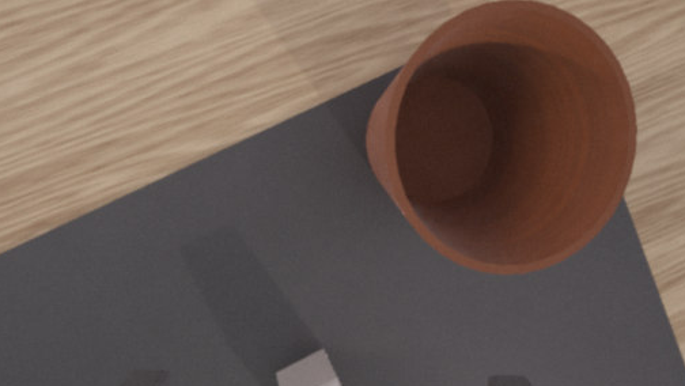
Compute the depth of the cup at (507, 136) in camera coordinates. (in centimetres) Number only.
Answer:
24
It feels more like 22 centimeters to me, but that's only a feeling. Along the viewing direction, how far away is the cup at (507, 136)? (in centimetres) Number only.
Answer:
24
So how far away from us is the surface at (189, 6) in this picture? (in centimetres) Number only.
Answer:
23
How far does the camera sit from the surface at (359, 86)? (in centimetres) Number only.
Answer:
24
